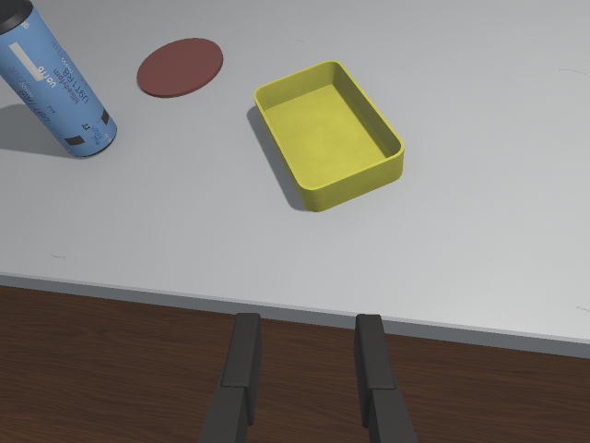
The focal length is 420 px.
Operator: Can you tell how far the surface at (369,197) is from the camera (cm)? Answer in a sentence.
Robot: The camera sees the surface at (369,197) at a depth of 33 cm.
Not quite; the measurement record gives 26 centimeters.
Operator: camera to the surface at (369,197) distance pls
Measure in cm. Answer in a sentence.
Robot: The z-distance from the camera to the surface at (369,197) is 26 cm.
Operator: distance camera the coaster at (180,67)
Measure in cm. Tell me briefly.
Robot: The camera depth at the coaster at (180,67) is 36.4 cm.
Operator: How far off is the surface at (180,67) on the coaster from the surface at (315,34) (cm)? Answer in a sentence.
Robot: The direct distance between the surface at (180,67) on the coaster and the surface at (315,34) works out to 12 cm.
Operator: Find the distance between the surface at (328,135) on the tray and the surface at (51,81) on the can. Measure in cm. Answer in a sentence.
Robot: The surface at (328,135) on the tray and the surface at (51,81) on the can are 18.3 cm apart.
